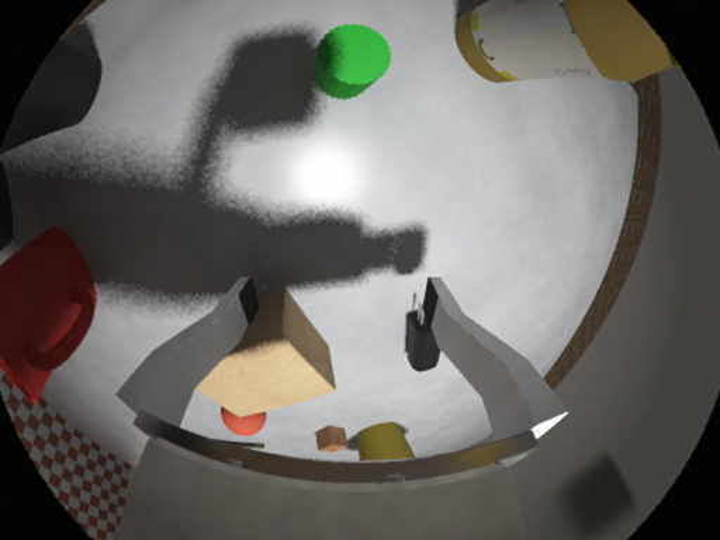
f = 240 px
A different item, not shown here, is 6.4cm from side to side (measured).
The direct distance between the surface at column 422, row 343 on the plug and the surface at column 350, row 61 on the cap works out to 15cm.
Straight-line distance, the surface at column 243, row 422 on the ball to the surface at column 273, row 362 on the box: 9cm.
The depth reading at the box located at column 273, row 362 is 10cm.
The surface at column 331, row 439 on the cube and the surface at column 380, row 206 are 24cm apart.
